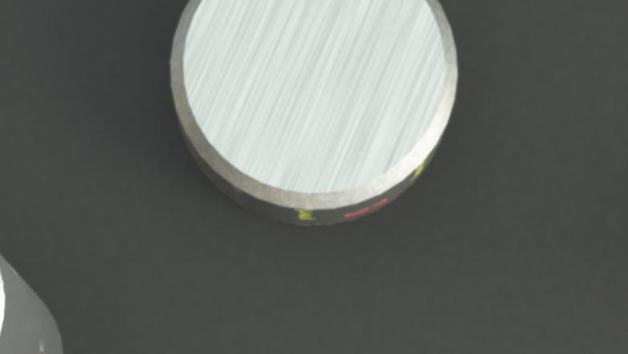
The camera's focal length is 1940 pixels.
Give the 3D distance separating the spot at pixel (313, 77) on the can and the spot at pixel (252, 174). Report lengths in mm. About 34mm.
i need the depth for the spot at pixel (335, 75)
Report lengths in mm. About 569mm.
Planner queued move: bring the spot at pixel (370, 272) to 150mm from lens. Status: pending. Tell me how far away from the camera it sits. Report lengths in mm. About 593mm.
